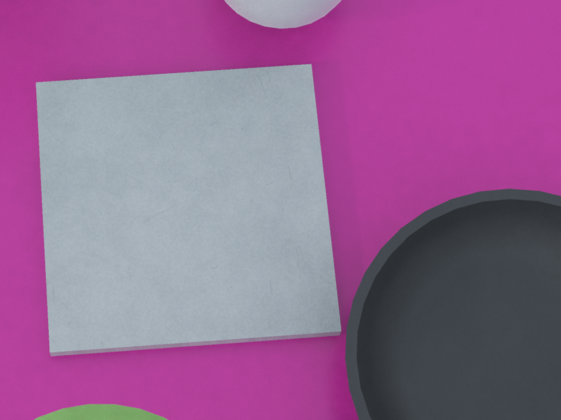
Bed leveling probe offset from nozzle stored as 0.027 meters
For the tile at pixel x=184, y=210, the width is 0.08 meters.
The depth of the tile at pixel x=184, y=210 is 0.473 meters.
